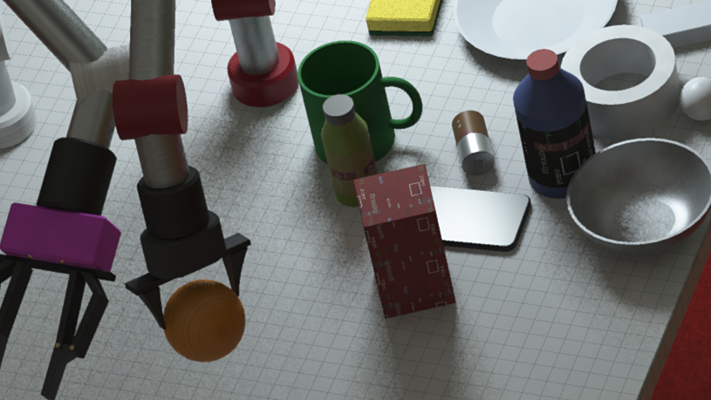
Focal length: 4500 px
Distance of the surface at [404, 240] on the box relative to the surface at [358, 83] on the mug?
1 foot
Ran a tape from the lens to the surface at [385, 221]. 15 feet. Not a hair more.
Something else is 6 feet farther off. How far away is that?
21 feet
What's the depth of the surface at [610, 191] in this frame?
15.5 feet
